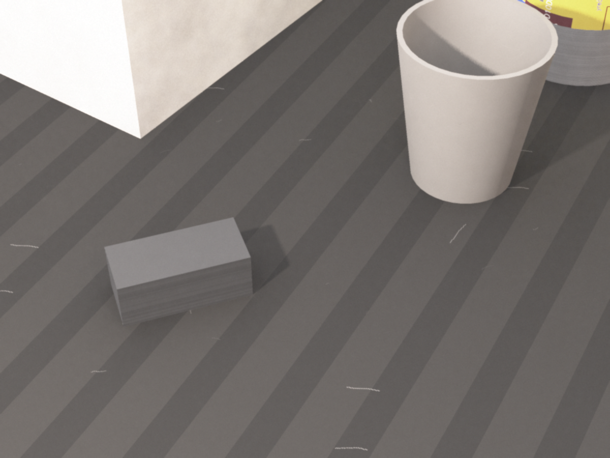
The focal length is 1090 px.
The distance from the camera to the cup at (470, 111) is 537 millimeters.
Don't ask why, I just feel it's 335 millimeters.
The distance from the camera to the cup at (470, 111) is 537 millimeters.
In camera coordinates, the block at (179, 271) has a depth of 517 millimeters.
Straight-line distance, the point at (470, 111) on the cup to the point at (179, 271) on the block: 163 millimeters.
